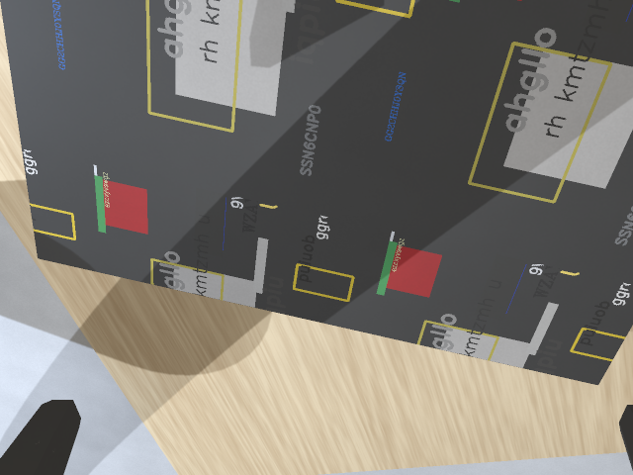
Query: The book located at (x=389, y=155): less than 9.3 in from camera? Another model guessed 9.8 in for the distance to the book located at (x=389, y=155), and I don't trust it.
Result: yes
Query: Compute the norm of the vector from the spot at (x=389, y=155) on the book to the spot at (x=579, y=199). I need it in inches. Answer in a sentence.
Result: It comes to 2.4 in.
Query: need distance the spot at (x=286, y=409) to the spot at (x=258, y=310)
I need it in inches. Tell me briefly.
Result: Roughly 2.6 in.
